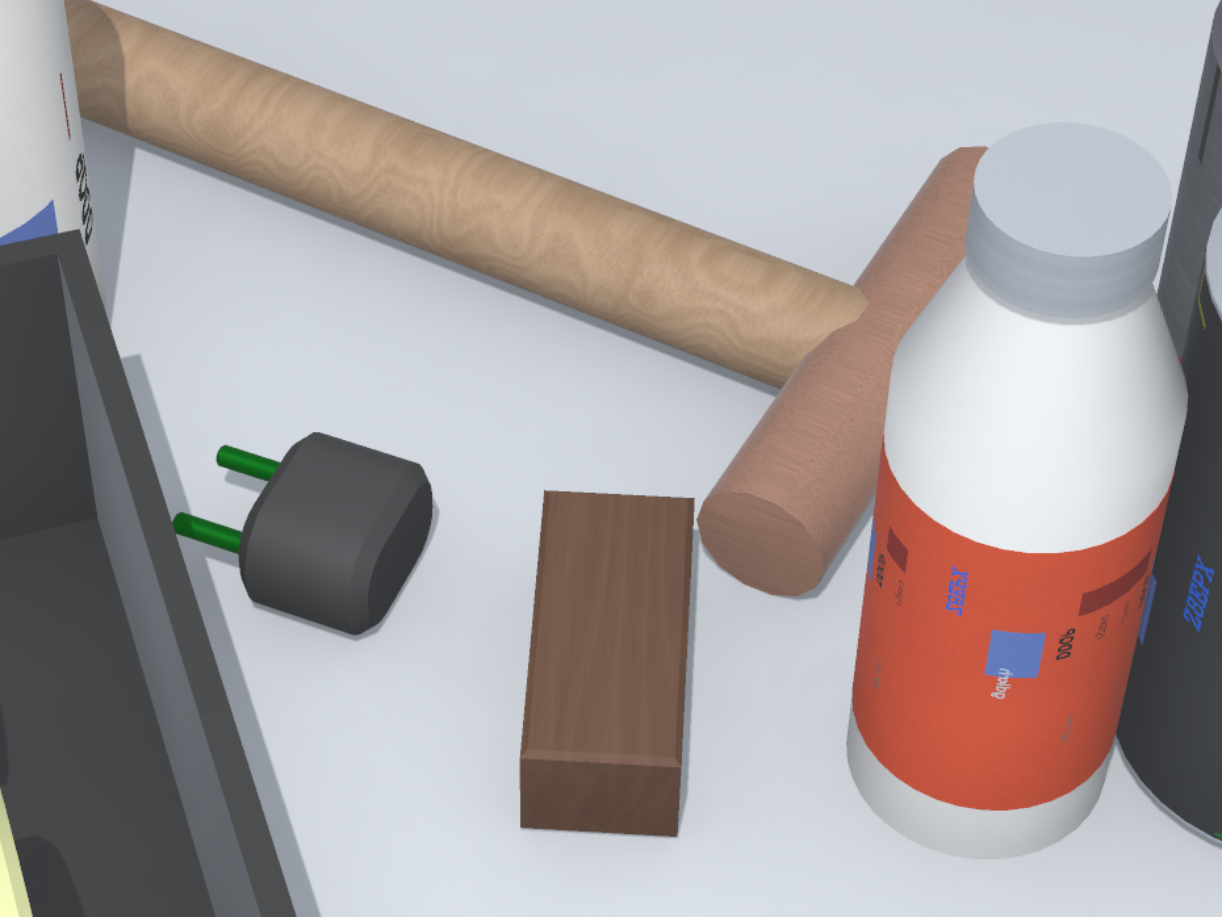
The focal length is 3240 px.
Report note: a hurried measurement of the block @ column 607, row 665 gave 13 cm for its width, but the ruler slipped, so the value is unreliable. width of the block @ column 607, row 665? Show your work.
Distance ≈ 58.5 cm
Edges: (530, 659), (685, 667)
Size in the image = √((685 − 530)² + (667 − 659)²) = 155 px
Physical size = distance × size in the image / focal length = 58.5 × 155 / 3240 = 2.8 cm
